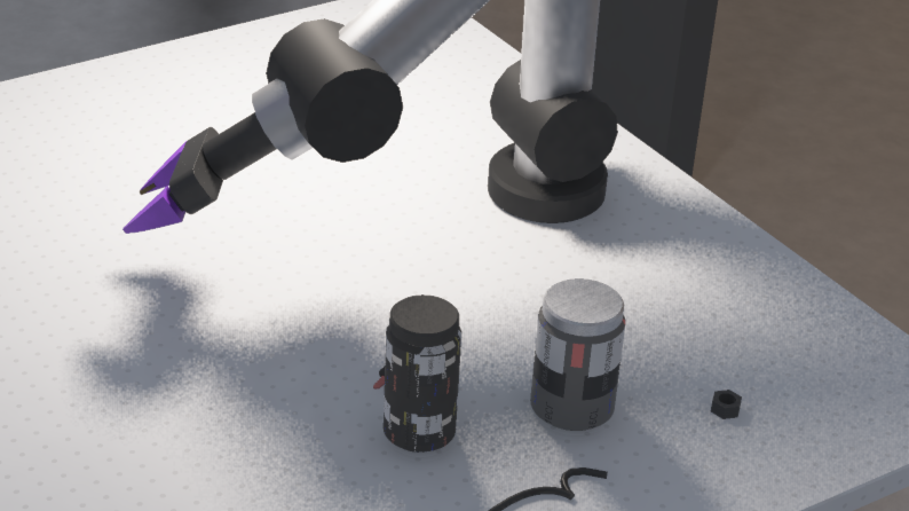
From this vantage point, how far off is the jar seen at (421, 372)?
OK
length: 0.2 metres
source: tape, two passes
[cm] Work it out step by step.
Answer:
Physical size = 20.0 cm (as stated)
Endpoints: (419, 452), (425, 295)
Apparent size = √((425 - 419)² + (452 - 295)²) = 157 px
Focal length ≈ 1720 px
Depth = focal length × physical size / apparent size = 1720 × 20.0 / 157 = 219.1 cm
